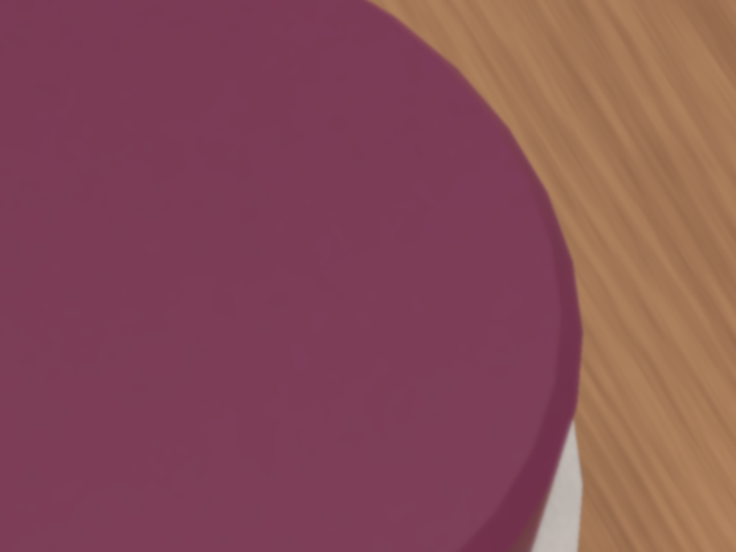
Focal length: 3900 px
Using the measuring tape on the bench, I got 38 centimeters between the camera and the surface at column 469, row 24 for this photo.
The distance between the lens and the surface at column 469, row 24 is 38 centimeters.
